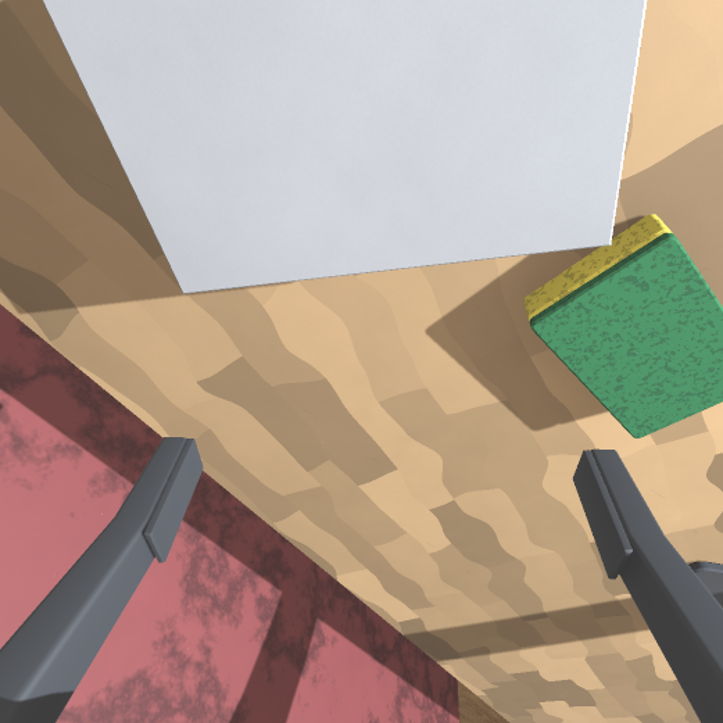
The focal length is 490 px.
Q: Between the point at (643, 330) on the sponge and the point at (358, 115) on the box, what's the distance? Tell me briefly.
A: About 16.5 centimetres apart.
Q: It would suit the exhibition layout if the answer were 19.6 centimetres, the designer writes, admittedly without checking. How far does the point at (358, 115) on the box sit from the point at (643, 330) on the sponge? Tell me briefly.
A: Approximately 16.5 centimetres.
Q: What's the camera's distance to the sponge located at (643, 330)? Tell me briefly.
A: 22.4 centimetres.
